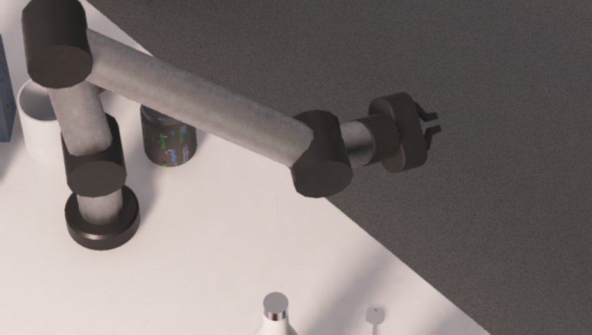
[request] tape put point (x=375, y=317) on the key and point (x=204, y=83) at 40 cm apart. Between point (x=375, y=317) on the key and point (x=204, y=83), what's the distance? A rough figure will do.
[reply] 40 cm
